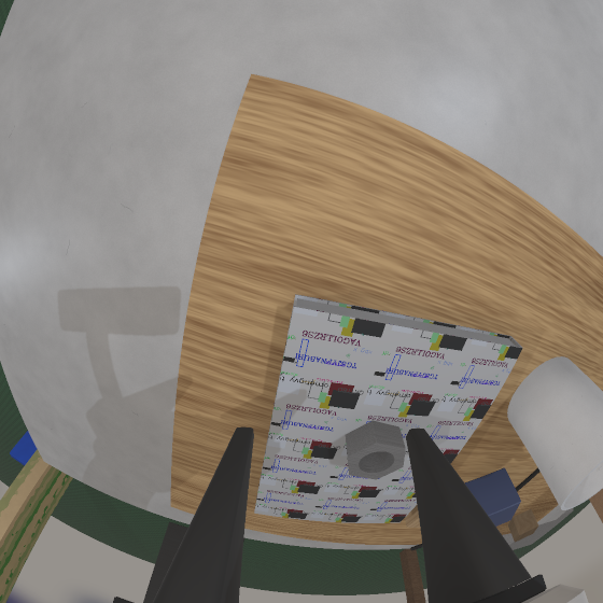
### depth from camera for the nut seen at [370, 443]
The nut seen at [370, 443] is at a depth of 17.3 cm.

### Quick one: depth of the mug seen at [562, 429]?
Measured from the camera, the mug seen at [562, 429] is 14.1 cm away.

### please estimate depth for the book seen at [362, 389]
The range from the camera to the book seen at [362, 389] is 17.8 cm.

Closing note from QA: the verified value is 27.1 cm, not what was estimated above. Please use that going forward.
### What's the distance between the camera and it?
The camera is separated from the book seen at [362, 389] by 27.1 cm.

